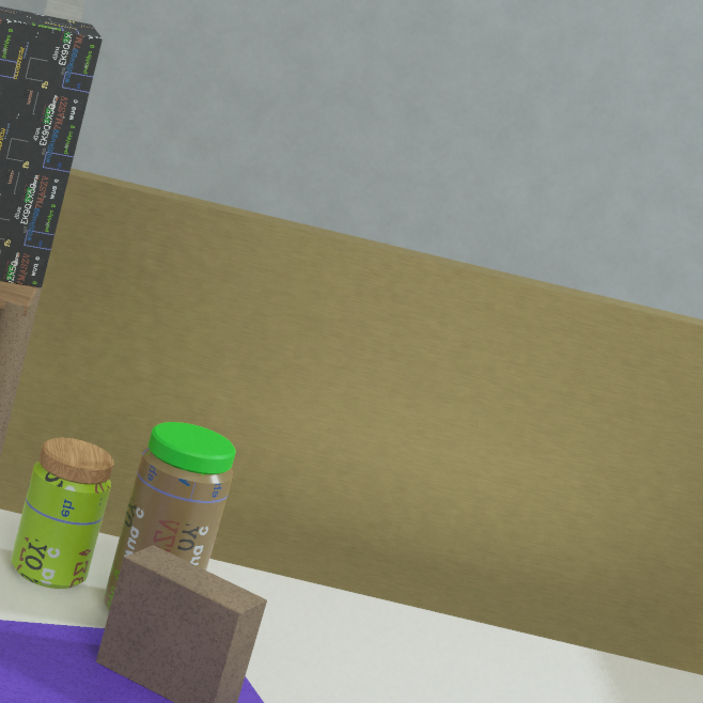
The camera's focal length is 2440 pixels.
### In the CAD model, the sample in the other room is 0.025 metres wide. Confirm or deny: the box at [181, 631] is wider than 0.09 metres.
Yes.

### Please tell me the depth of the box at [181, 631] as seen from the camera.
1.7 metres.

